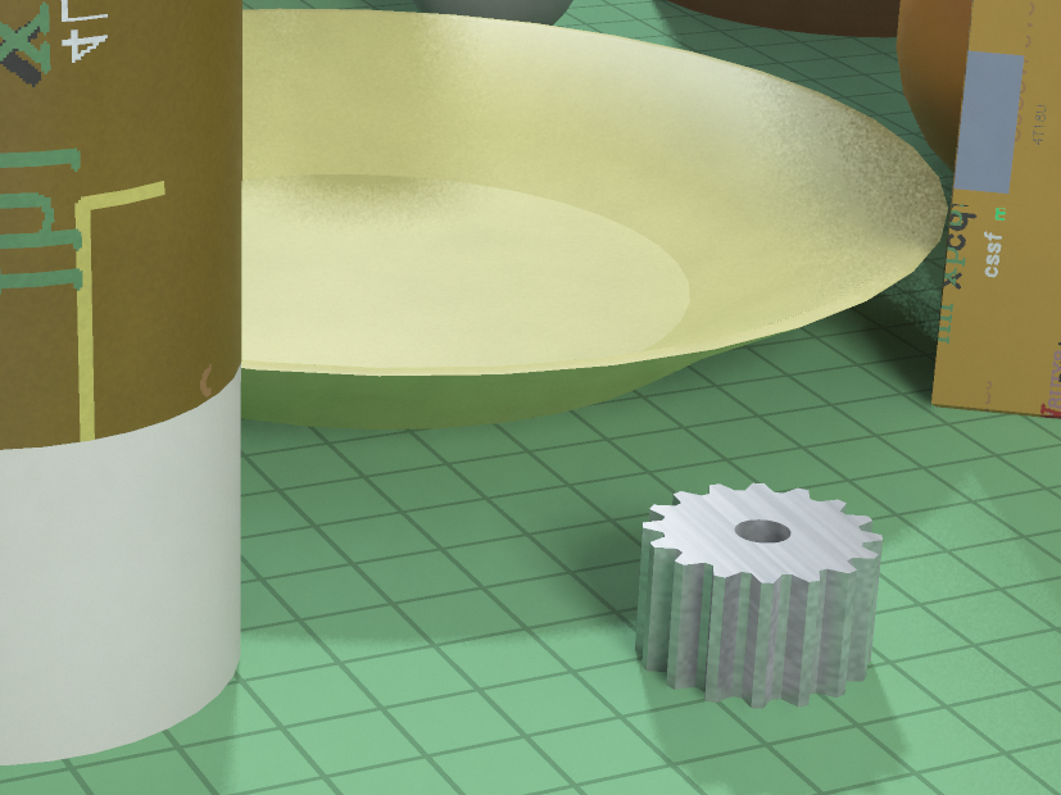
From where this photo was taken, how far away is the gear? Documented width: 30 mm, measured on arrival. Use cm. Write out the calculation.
Actual size ≈ 3.0 cm, as given
Endpoints: (639, 584), (875, 607)
Size in the image = √((875 - 639)² + (607 - 584)²) = 237 px
Focal length ≈ 3040 px
Distance from the camera = focal length · actual size / size in the image = 3040 · 3.0 / 237 = 38.5 cm
